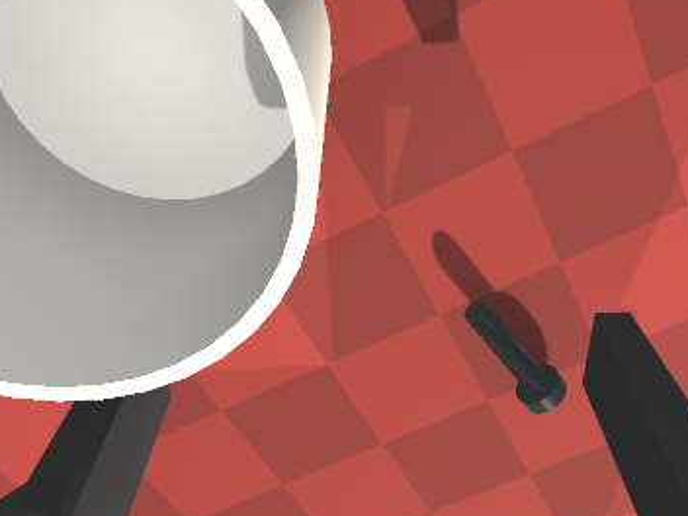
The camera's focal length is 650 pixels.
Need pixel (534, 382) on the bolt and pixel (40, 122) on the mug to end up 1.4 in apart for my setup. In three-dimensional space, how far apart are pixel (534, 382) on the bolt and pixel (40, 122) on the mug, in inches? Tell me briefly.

About 6.2 in apart.

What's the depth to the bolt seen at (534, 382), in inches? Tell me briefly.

Maybe 7.8 in.

